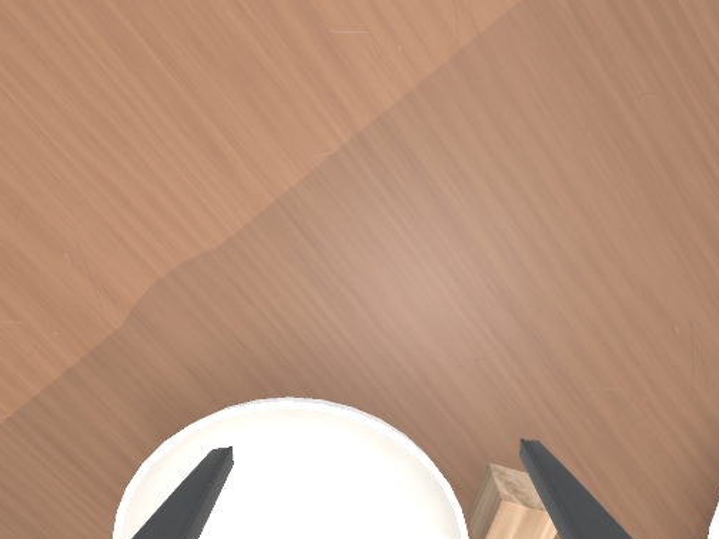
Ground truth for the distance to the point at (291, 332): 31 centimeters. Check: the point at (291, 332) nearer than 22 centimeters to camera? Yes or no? No.
